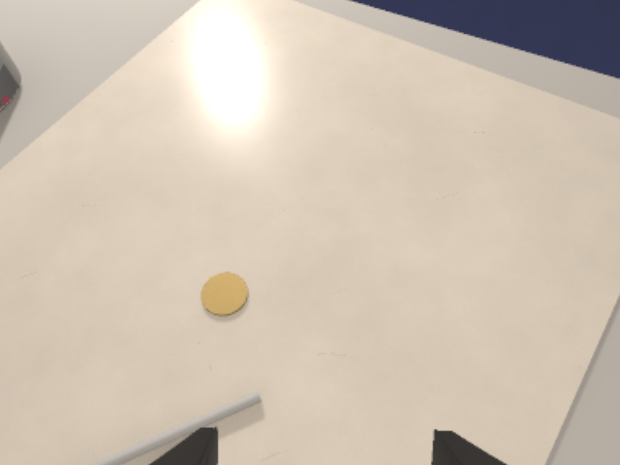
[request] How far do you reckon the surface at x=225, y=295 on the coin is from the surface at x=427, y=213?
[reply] 4.5 inches
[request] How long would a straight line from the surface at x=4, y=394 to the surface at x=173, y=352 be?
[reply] 3.2 inches
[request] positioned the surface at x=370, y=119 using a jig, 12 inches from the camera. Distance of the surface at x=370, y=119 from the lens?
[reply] 12 inches
